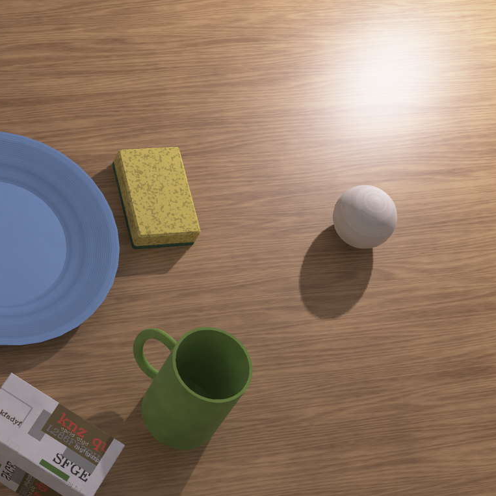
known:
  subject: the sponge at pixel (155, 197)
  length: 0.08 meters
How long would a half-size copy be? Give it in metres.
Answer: 0.04
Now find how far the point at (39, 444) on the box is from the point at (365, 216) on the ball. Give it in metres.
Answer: 0.33
